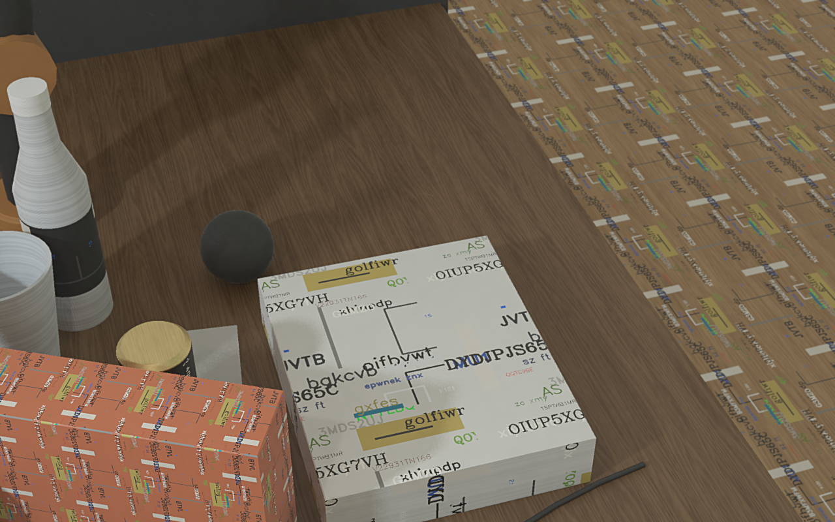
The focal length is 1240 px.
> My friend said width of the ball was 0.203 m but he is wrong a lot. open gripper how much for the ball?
0.065 m
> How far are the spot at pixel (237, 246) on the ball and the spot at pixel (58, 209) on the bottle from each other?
0.161 m
